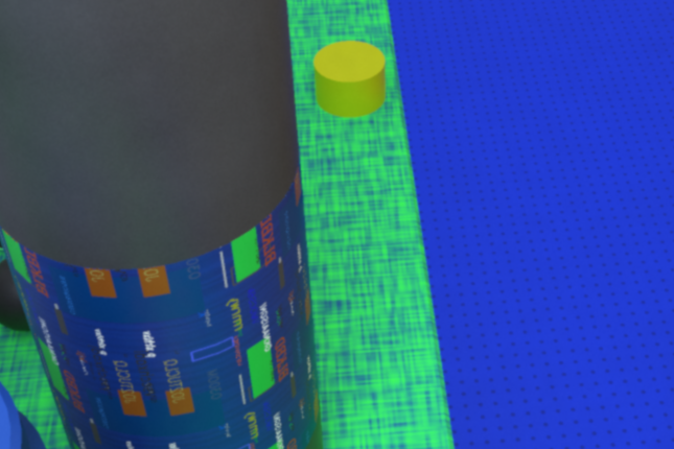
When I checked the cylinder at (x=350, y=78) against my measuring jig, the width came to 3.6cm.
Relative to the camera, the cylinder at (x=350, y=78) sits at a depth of 58.1cm.
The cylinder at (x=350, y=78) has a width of 3.6cm.
